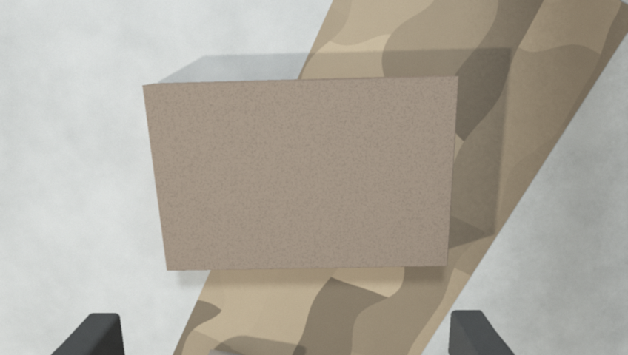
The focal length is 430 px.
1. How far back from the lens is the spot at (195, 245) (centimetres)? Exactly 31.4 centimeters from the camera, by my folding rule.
31.4 centimeters.
